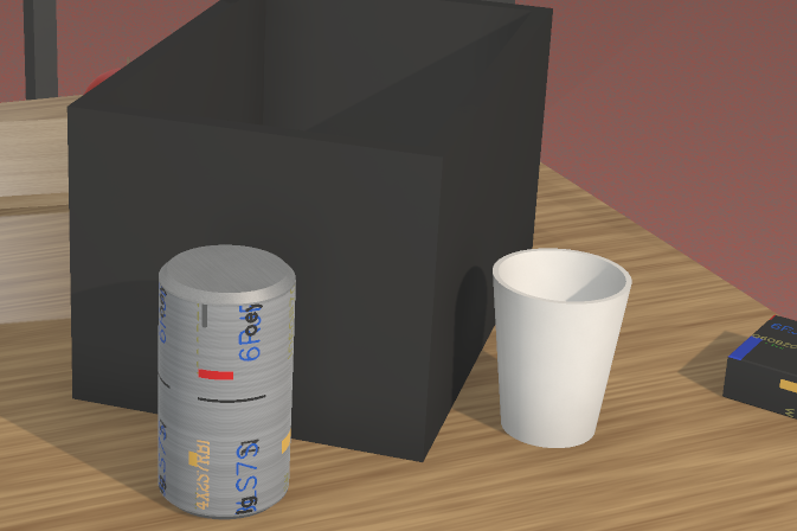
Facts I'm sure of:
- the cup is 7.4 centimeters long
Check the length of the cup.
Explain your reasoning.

Real span ≈ 7.4 cm, as given
No estimate is needed, so the answer is 7.4 cm.
